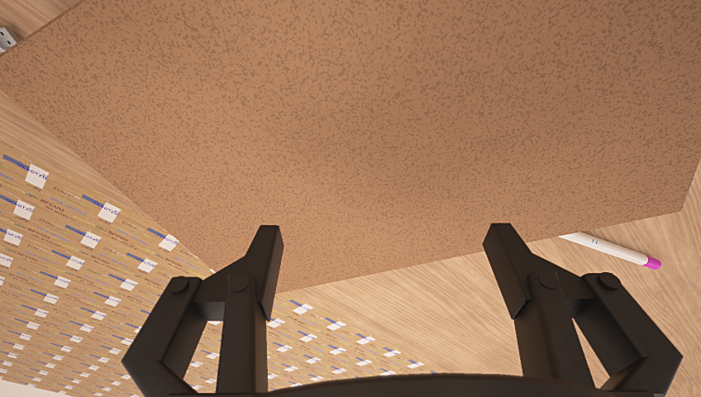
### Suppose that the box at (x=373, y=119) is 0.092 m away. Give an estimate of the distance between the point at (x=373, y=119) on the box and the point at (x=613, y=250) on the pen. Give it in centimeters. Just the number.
16.2

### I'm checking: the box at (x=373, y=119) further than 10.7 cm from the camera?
no

